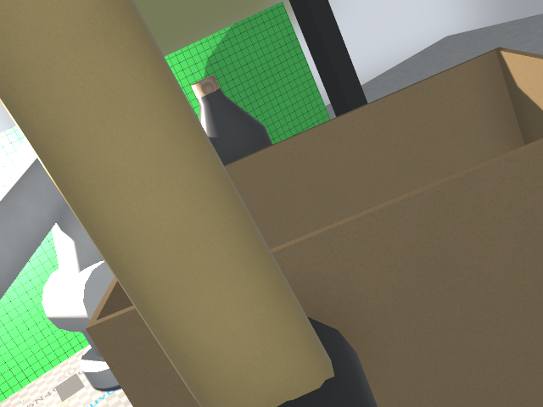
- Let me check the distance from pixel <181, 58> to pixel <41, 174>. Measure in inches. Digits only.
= 14.2
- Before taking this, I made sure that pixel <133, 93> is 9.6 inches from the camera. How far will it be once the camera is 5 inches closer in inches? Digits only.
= 4.6
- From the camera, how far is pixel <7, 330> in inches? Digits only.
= 35.3
